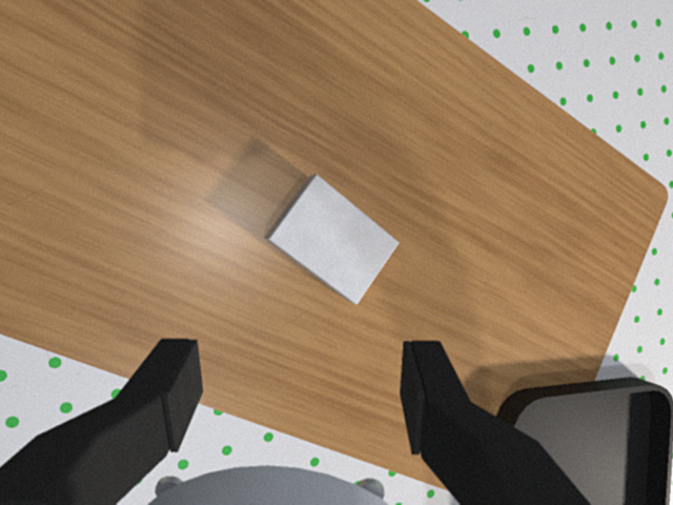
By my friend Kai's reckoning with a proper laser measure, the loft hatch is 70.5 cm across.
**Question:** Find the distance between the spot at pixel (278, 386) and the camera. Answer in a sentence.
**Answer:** Seen from the camera, the spot at pixel (278, 386) lies at a depth of 33.2 cm.

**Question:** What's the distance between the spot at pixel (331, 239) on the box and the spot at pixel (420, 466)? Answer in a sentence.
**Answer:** The 3D distance between the spot at pixel (331, 239) on the box and the spot at pixel (420, 466) comes to 20.1 cm.

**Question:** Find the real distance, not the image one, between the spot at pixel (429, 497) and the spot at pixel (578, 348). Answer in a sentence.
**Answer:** The distance from the spot at pixel (429, 497) to the spot at pixel (578, 348) is 18.5 cm.

